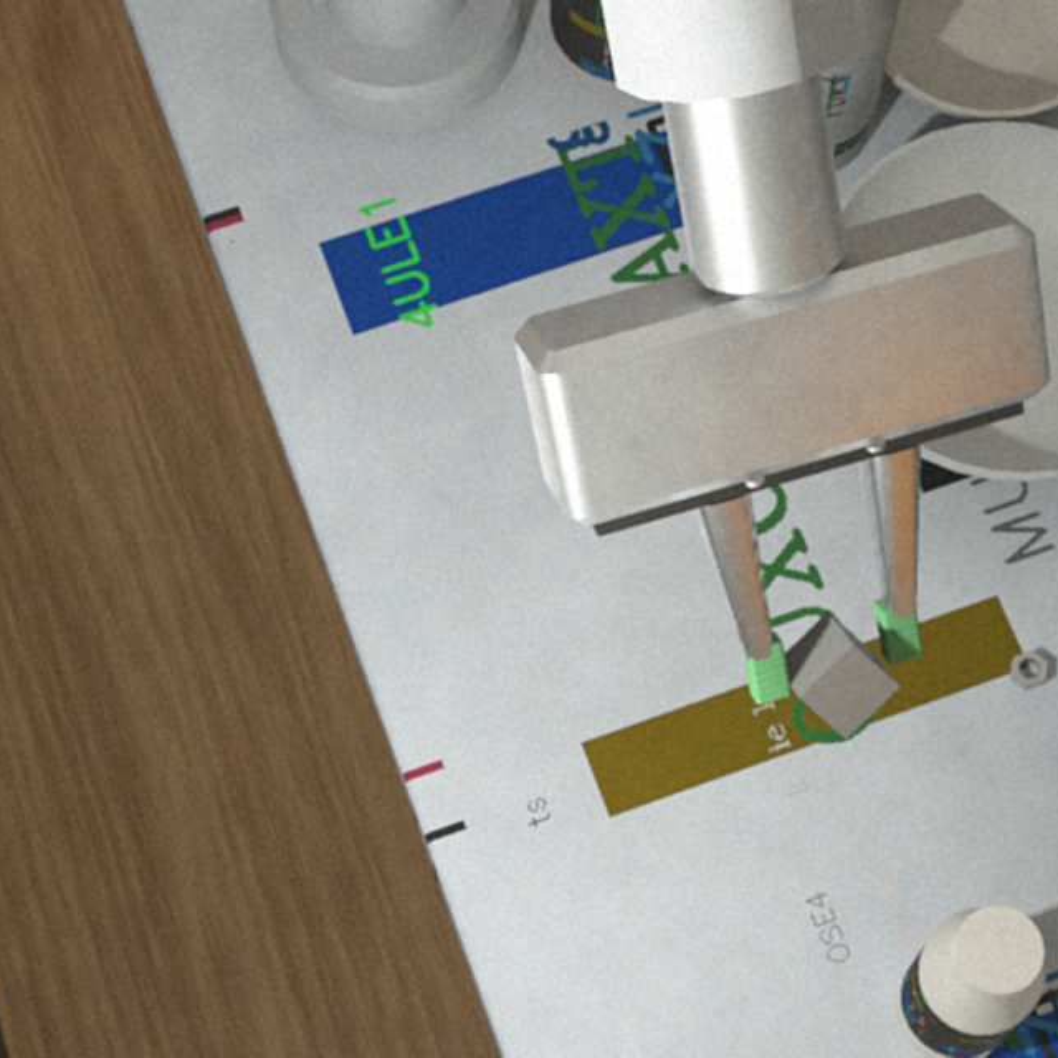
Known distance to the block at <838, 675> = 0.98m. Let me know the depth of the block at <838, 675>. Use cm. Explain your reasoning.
Distance from the camera: about 98.0 cm (your figure)
There's nothing to calculate: the depth is 98.0 cm.
